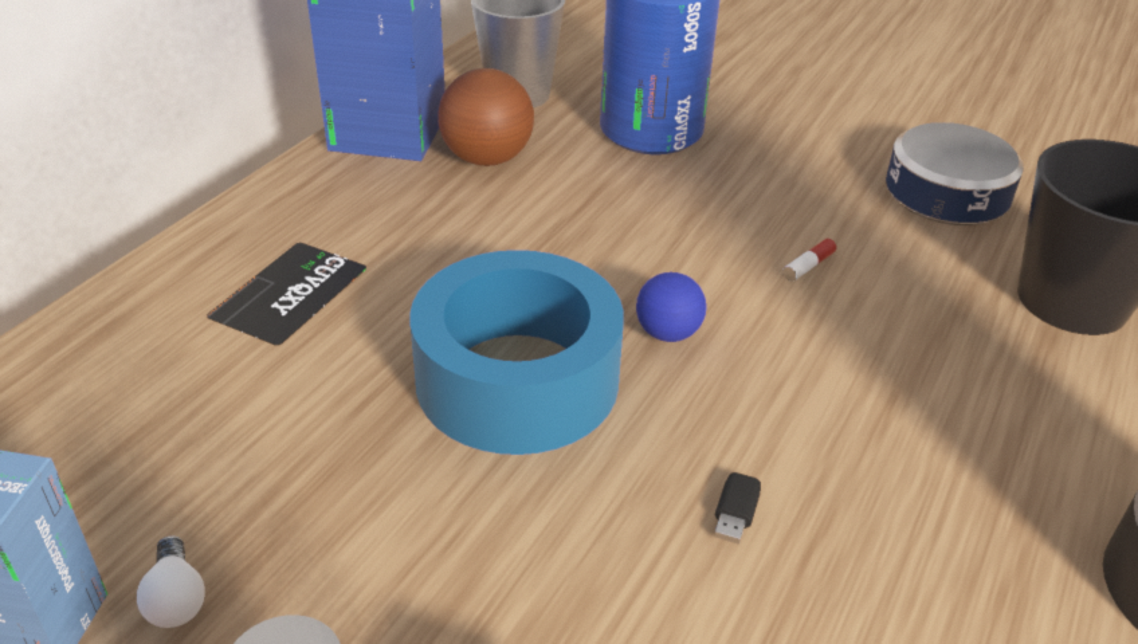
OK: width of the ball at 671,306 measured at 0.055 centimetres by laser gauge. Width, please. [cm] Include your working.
0.055 centimetres can't be right, so I'll go by the picture.
Depth ≈ 58.7 cm
Edges: (636, 307), (705, 307)
Size in the image = 705 - 636 = 69 px
Focal length ≈ 1060 px
Actual size = depth · size in the image / focal length = 58.7 · 69 / 1060 = 3.8 cm
